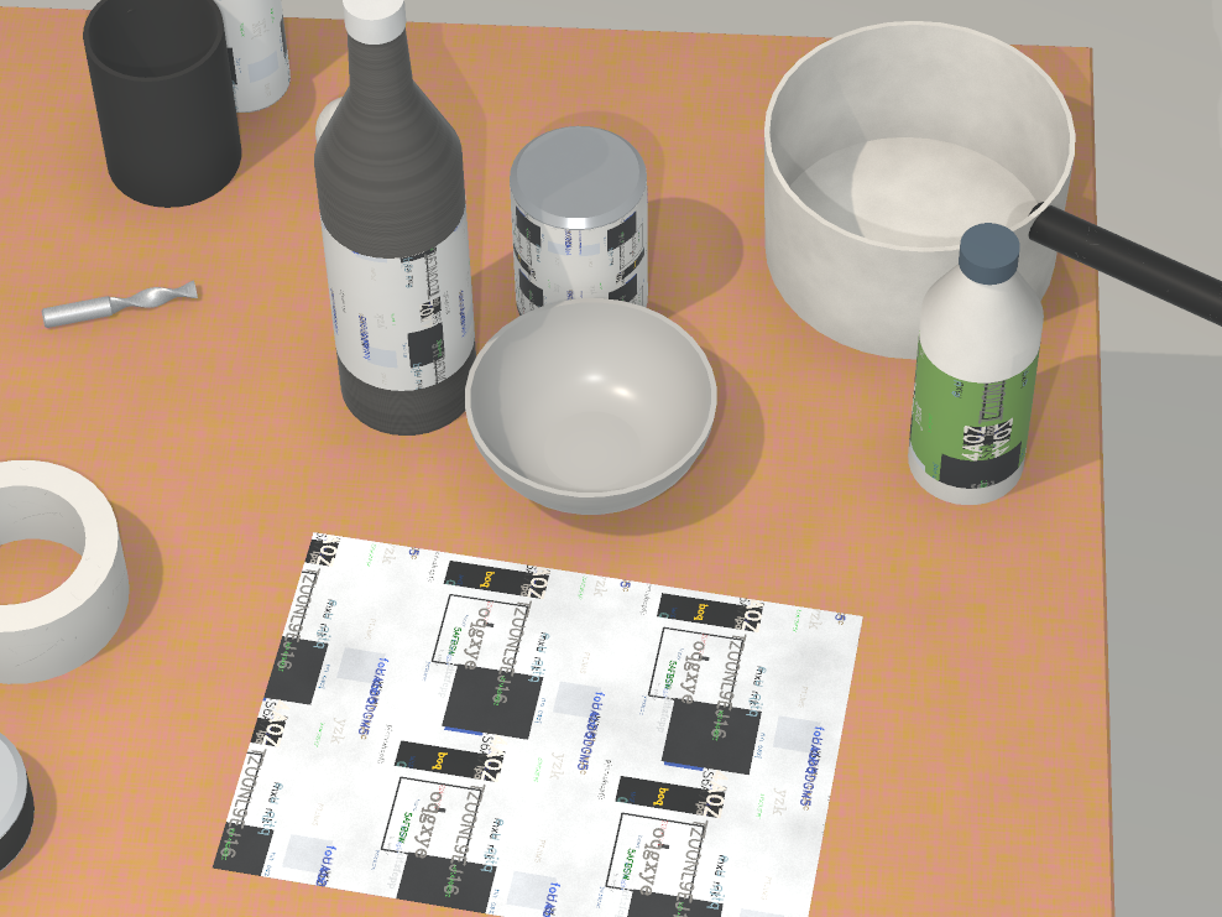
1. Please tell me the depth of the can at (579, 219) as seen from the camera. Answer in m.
Seen from the camera, the can at (579, 219) lies at a depth of 1.87 m.
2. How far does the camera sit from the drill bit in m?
Along the camera's viewing axis, the drill bit is 1.97 m out.
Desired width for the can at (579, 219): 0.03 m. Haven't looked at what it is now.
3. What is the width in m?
The can at (579, 219) has a width of 0.07 m.
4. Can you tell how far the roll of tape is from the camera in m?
The camera sees the roll of tape at a depth of 1.86 m.
